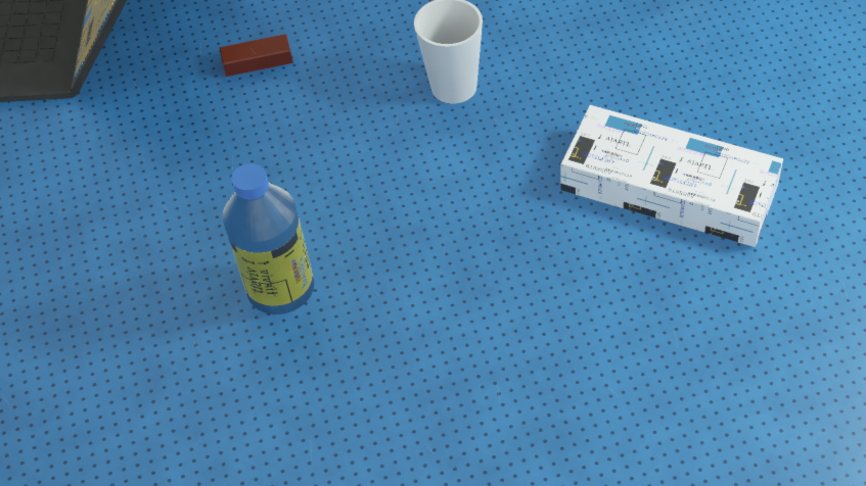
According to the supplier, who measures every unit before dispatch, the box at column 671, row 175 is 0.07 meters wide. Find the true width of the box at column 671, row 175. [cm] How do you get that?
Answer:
Actual size = 7.0 cm, as given
So the width is 7.0 cm.
